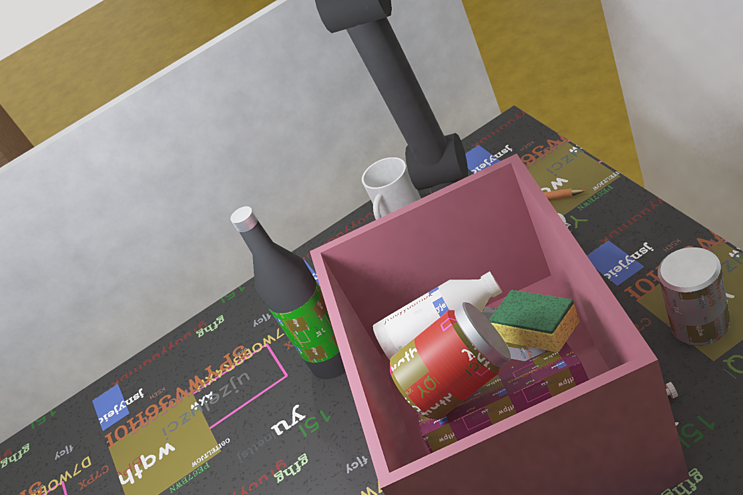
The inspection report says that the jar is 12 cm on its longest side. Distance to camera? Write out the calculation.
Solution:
True size = 12.0 cm (your figure)
Opposite edges: (404, 397), (492, 326)
Size in pixels = √((492 − 404)² + (397 − 326)²) = 113 px
Focal length ≈ 920 px
Depth = focal length × true size / size in pixels = 920 × 12.0 / 113 = 97.7 cm
